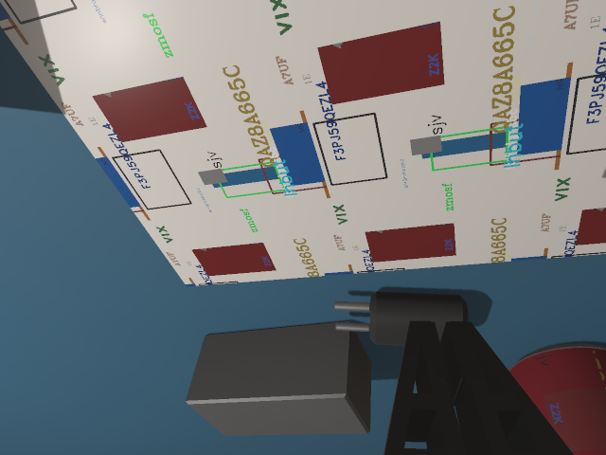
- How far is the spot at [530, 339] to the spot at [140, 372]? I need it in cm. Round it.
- 26 centimetres.
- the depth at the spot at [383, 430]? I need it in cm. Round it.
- 37 centimetres.
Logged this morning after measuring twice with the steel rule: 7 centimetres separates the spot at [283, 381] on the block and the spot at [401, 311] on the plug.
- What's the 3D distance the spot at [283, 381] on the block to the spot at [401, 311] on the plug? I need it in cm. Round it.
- 7 centimetres.
